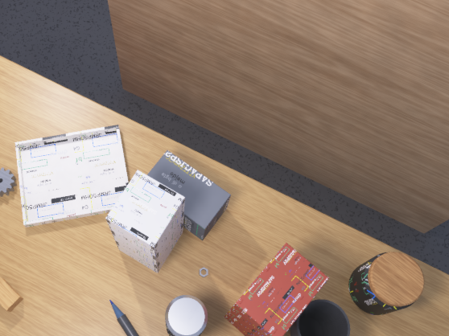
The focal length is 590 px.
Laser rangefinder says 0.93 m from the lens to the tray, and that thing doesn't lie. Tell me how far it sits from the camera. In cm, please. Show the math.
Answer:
Distance from the camera: about 93.0 cm, as given
Answer: 93.0 cm
